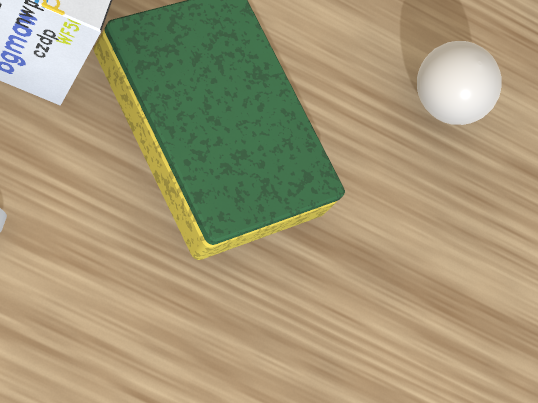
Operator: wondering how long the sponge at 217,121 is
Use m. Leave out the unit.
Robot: 0.111
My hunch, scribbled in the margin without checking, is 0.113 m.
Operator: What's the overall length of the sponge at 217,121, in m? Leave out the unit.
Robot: 0.111
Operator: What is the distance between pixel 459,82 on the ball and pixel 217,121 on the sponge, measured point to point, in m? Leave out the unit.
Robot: 0.121
